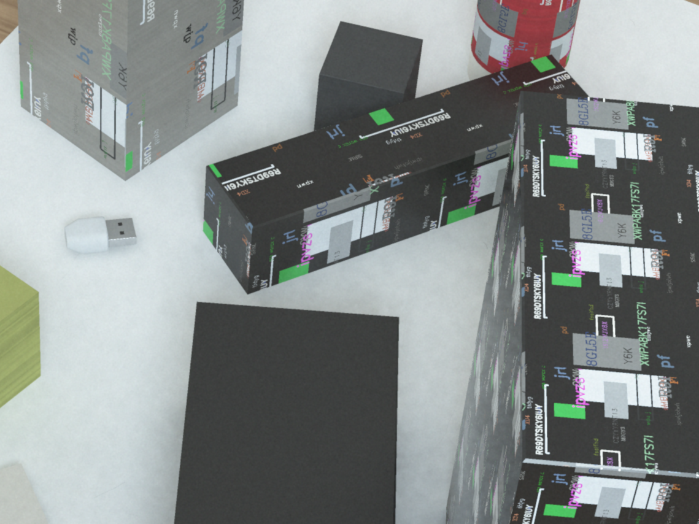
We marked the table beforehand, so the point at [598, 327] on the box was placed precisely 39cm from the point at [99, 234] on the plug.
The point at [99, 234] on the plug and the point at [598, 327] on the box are 39cm apart.
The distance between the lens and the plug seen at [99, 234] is 108cm.
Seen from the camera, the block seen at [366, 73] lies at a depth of 113cm.
